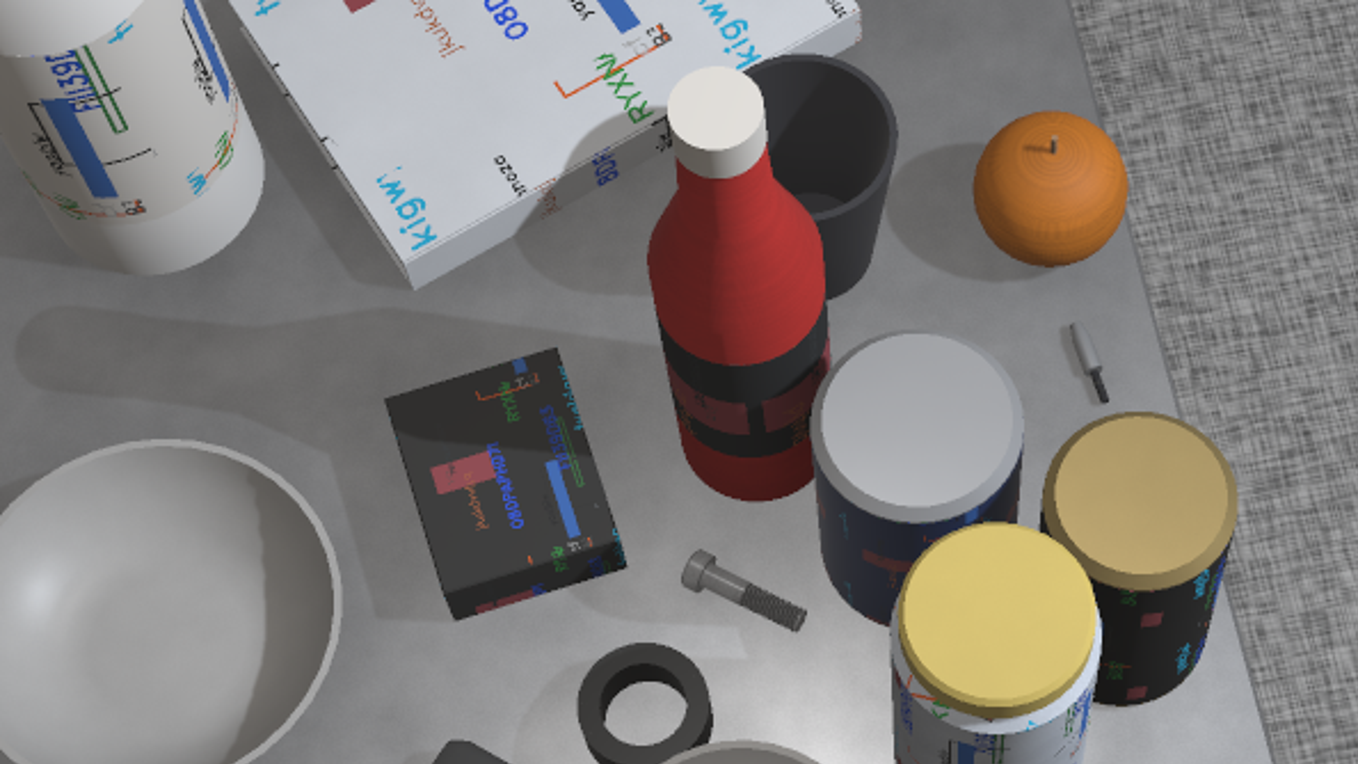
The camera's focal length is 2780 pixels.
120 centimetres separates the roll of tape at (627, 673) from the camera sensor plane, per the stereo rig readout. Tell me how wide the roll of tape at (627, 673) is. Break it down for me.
Depth ≈ 120.0 cm (your figure)
Endpoints: (587, 736), (699, 675)
Span in pixels = √((699 − 587)² + (736 − 675)²) = 128 px
Actual span = depth × span in pixels / focal length = 120.0 × 128 / 2780 = 5.5 cm
